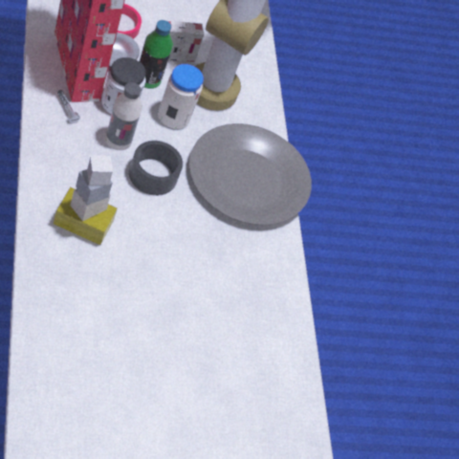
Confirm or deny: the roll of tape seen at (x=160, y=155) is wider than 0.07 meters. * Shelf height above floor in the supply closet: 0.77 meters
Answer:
Yes.
